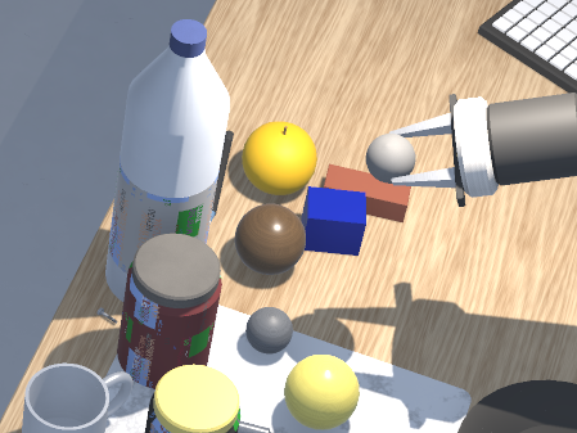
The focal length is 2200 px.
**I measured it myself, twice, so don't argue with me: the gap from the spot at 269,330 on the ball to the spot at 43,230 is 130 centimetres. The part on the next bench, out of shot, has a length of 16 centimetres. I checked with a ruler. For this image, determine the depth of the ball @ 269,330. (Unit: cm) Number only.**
207

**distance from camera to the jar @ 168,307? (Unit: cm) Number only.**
197

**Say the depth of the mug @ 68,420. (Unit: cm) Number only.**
201

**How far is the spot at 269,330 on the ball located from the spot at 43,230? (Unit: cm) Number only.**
130

